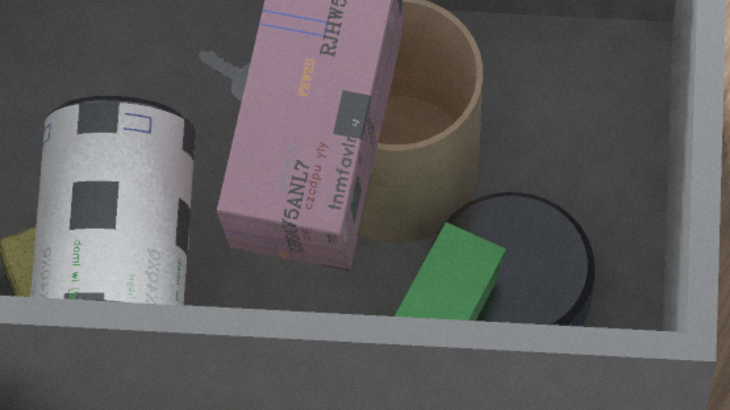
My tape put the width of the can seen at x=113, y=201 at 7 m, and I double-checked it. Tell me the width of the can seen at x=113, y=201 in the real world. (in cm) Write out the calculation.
7 m can't be right, so I'll go by the picture.
Depth ≈ 181.5 cm
Endpoints: (40, 194), (189, 204)
Apparent span = √((189 − 40)² + (204 − 194)²) = 149 px
Focal length ≈ 3740 px
Physical span = depth × apparent span ÷ focal length = 181.5 × 149 ÷ 3740 = 7.2 cm
